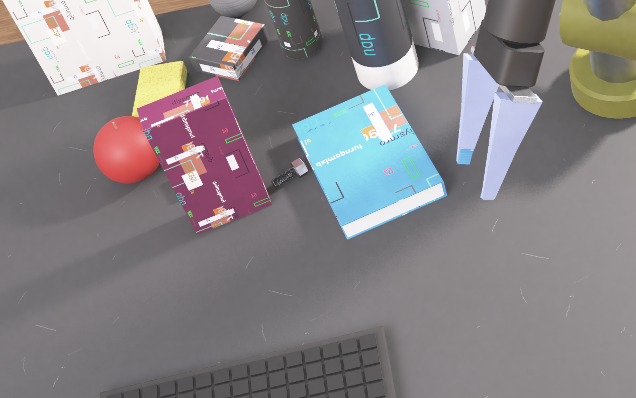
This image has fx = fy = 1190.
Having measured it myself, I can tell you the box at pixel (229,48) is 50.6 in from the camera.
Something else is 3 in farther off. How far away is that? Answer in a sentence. That would be 53.6 in.
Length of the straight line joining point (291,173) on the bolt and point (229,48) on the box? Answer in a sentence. I get 7.8 in.
